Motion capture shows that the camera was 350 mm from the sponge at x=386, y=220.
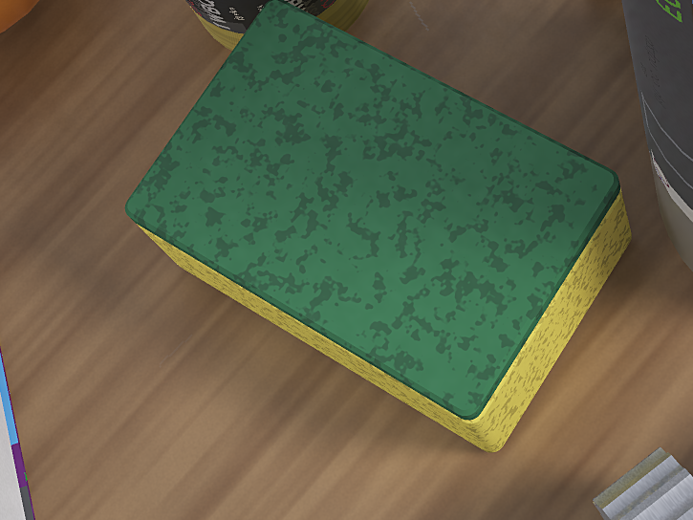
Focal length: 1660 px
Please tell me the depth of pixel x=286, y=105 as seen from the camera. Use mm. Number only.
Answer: 365
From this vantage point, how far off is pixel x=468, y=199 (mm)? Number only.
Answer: 347
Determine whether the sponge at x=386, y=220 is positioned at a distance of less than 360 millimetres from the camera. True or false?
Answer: True.
